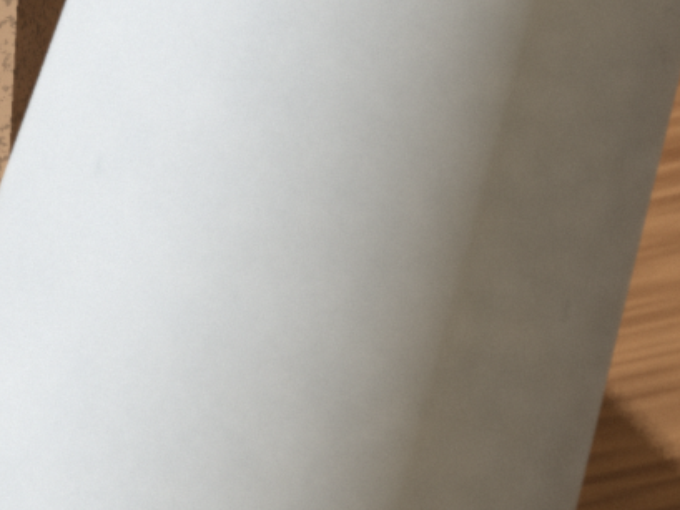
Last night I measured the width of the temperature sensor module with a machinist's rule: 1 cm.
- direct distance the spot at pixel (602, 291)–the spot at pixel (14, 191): 6.5 cm
